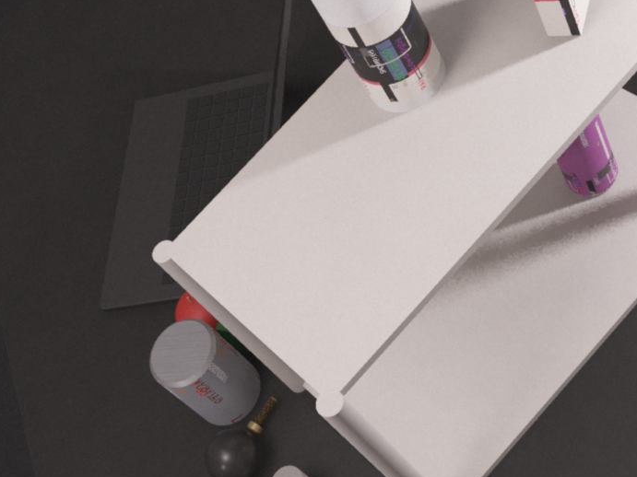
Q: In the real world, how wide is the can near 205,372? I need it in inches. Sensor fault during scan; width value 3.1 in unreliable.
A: about 2.8 in
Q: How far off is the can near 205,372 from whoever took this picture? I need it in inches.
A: about 43.9 in
